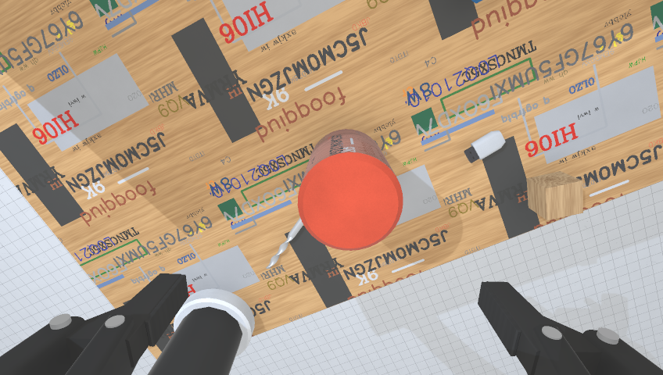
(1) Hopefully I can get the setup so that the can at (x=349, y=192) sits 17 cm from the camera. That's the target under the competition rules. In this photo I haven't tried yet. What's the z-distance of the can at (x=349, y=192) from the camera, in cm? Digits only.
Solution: 22.3
